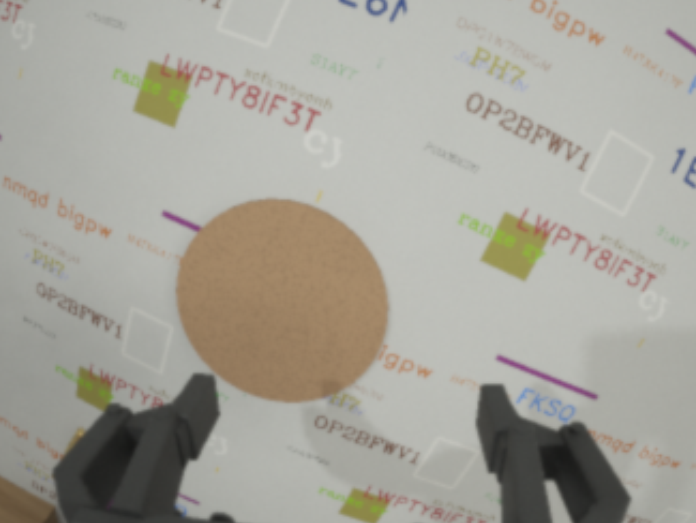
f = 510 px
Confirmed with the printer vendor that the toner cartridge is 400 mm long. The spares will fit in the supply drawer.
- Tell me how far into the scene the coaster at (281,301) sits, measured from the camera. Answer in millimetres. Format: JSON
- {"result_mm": 227}
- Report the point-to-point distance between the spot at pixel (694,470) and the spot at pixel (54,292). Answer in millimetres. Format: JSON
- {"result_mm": 385}
